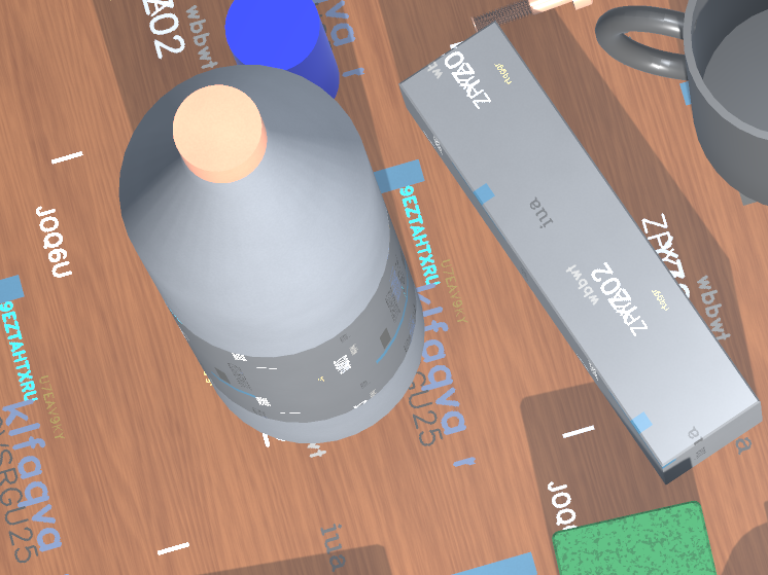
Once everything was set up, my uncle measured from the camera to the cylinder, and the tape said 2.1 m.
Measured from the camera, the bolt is 2.17 m away.
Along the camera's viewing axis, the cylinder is 2.1 m out.
